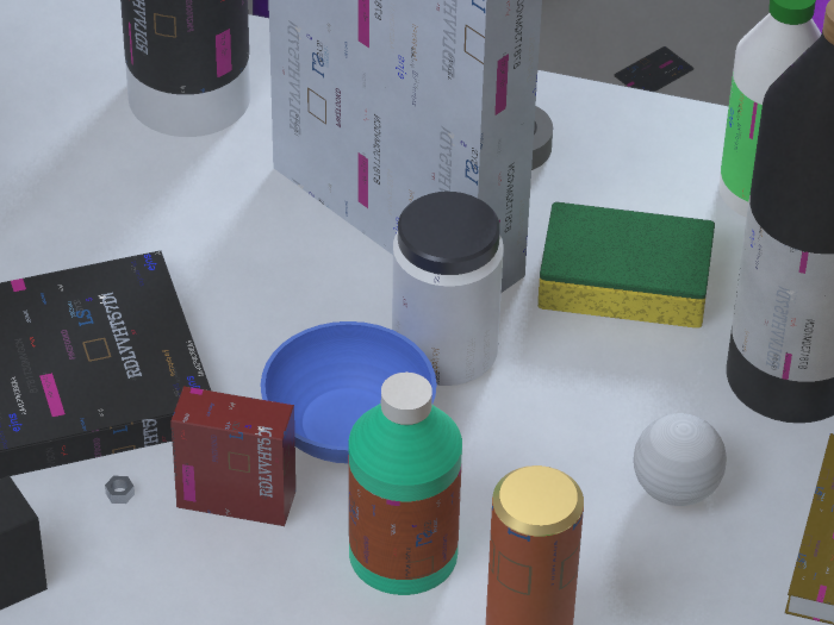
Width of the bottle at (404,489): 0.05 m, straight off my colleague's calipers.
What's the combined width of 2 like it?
That would be 0.1 m.
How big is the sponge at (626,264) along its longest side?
0.08 m end to end.
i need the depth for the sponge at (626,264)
That's 1.49 m.
